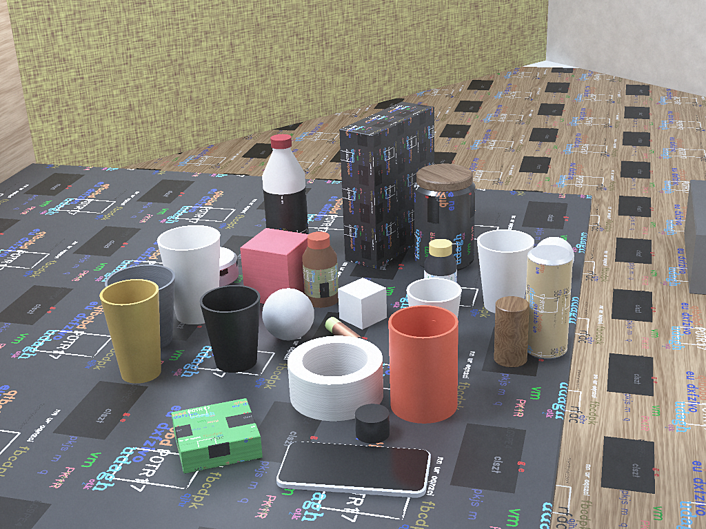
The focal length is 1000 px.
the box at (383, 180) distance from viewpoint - 1434 mm
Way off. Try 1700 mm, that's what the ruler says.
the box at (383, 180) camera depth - 1700 mm
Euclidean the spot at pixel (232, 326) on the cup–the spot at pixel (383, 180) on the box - 433 mm
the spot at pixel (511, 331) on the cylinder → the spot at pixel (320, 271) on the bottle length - 342 mm
